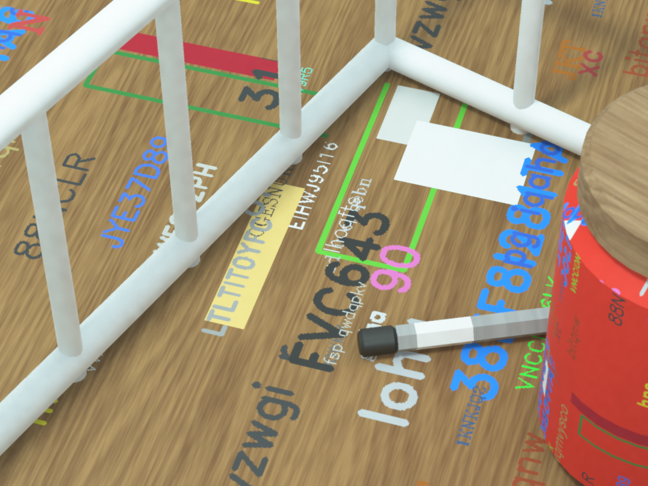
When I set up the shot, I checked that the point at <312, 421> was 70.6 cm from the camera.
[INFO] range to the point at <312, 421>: 70.6 cm
